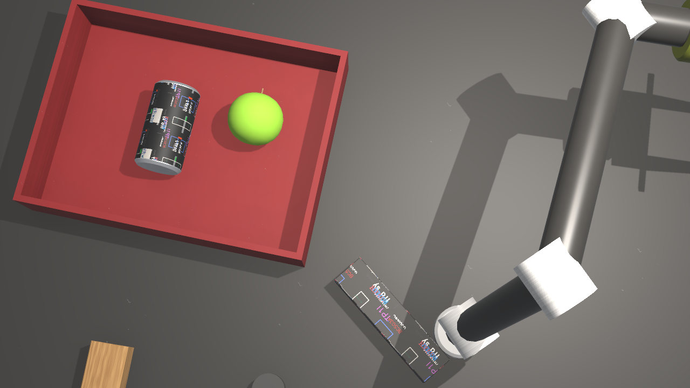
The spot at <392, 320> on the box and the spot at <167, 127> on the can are 16 inches apart.
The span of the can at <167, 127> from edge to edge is 2.5 inches.
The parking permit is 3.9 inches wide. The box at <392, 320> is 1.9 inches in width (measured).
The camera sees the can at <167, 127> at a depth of 48.3 inches.
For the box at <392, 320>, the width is 1.9 inches.
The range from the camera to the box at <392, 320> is 47.2 inches.
